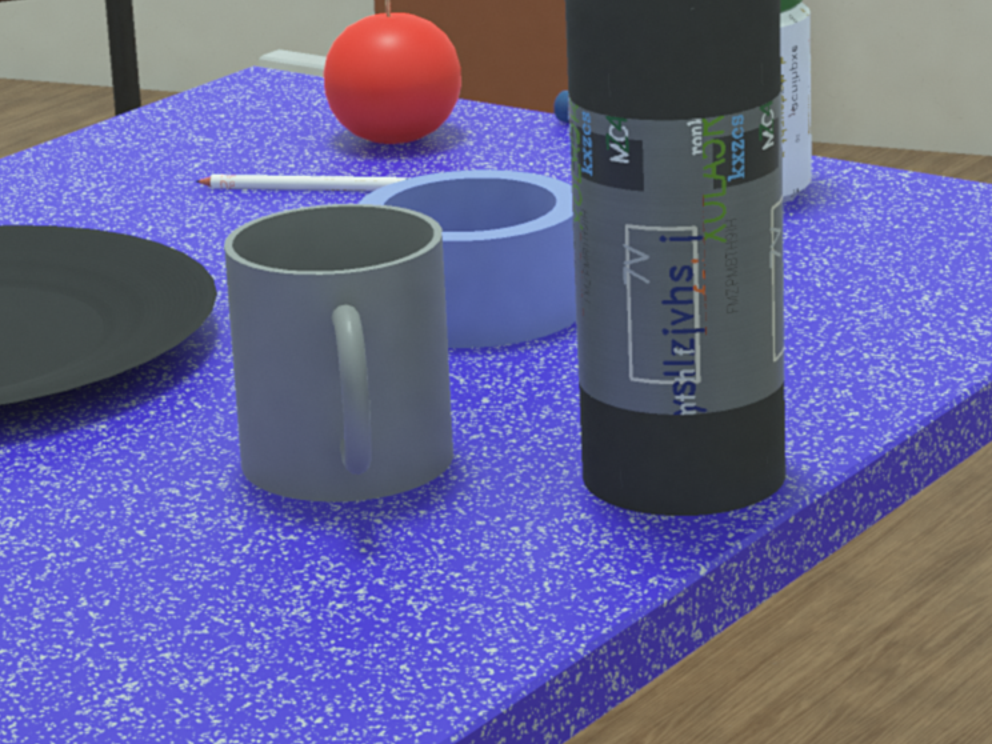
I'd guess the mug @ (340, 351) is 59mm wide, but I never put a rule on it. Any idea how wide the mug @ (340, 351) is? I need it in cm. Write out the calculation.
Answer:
Distance ≈ 108.5 cm
Opposite edges: (233, 359), (447, 346)
Span in the image = √((447 - 233)² + (359 - 346)²) = 214 px
Focal length ≈ 2890 px
Real span = distance × span in the image / focal length = 108.5 × 214 / 2890 = 8.0 cm
